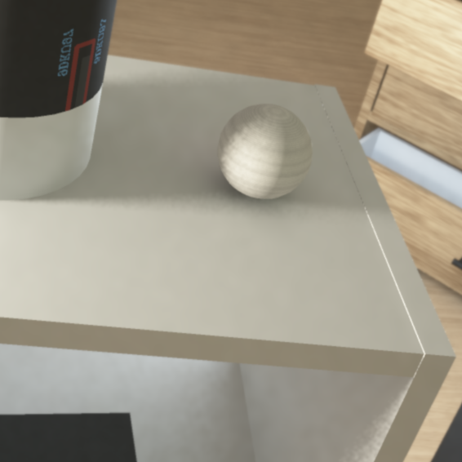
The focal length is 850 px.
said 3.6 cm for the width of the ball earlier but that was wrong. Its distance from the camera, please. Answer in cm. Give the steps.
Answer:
Real size ≈ 4.1 cm
Endpoints: (218, 151), (312, 151)
Size in the image = 312 - 218 = 94 px
Depth = focal length × real size / size in the image = 850 × 4.1 / 94 = 37.1 cm
